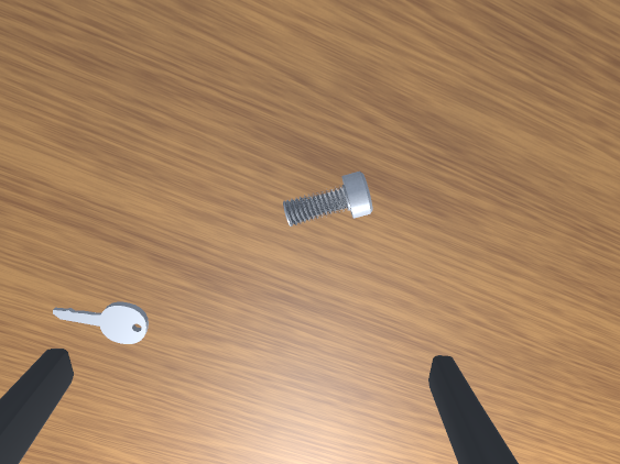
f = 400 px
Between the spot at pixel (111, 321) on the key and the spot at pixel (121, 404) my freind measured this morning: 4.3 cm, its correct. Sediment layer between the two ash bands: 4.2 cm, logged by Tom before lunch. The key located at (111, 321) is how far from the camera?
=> 14.6 cm.
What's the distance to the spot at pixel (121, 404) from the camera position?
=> 16.4 cm.
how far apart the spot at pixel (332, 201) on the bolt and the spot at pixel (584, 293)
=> 10.3 cm.
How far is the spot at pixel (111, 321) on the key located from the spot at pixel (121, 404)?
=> 4.3 cm.
